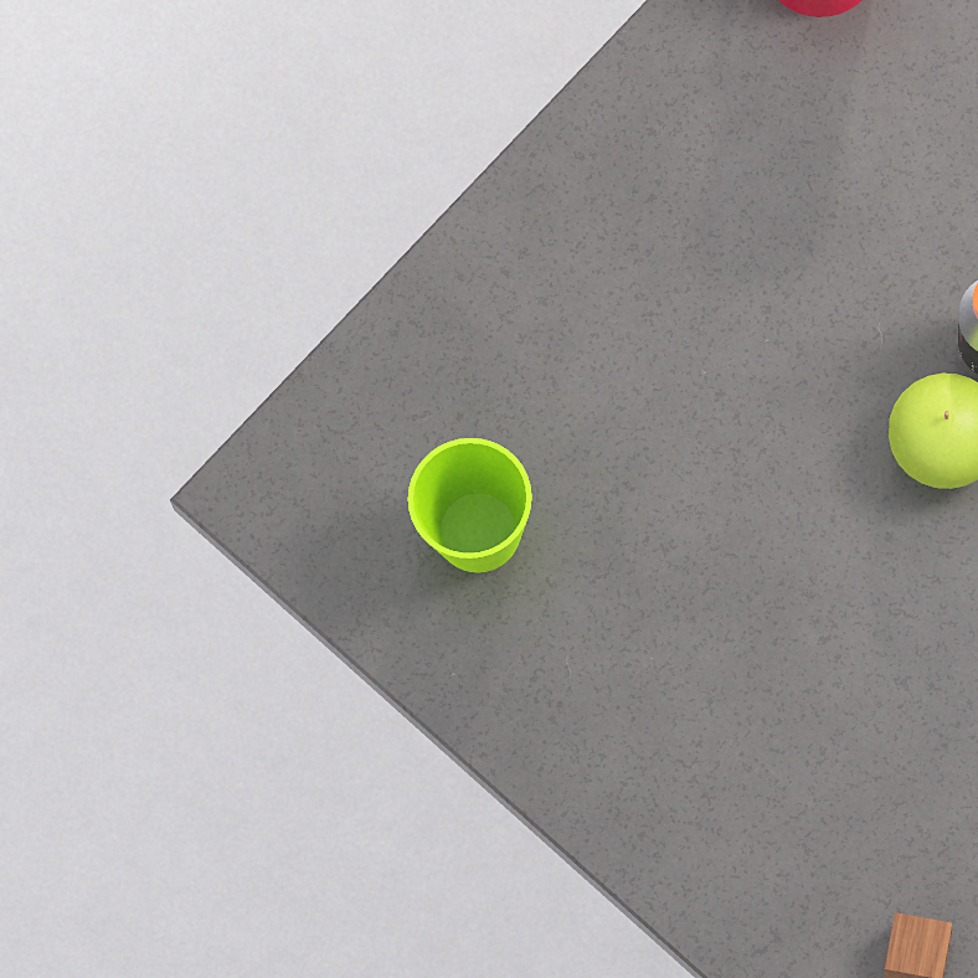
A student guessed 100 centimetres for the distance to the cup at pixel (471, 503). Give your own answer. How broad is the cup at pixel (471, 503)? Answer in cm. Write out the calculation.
Distance: about 377.1 cm
Edge pixels: (427, 455), (517, 545)
Size in pixels = sqrt((517 - 427)^2 + (545 - 455)^2) = 127 px
Focal length: about 6840 px
Physical size = distance * size in pixels / focal length = 377.1 * 127 / 6840 = 7.0 cm
